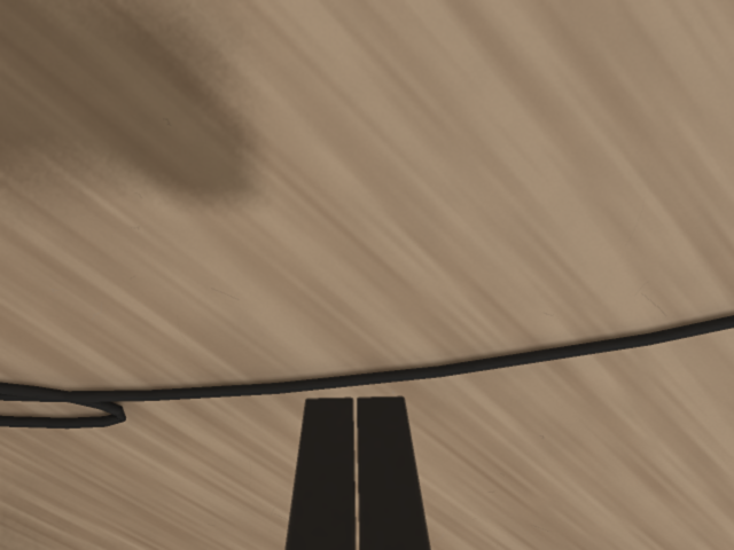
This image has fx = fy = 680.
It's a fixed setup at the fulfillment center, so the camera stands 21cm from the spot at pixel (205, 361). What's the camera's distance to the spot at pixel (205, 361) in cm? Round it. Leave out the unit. 21
